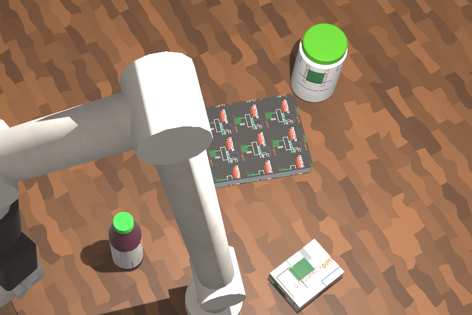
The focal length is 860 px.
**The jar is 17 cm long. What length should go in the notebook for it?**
17 cm

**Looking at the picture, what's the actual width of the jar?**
9 cm

